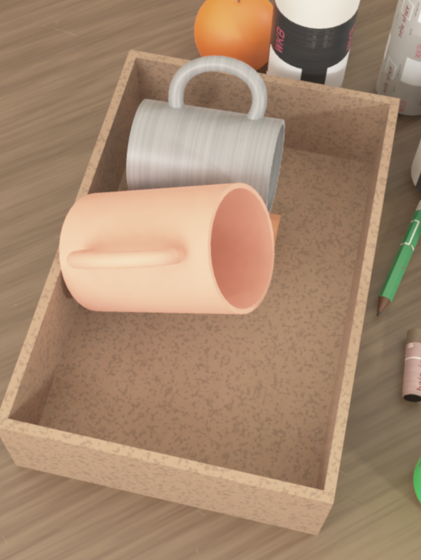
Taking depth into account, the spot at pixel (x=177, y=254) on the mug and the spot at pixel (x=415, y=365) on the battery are 20 cm apart.
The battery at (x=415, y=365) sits 61 cm from the camera.
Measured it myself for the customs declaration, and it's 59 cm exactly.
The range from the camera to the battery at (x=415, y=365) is 59 cm.
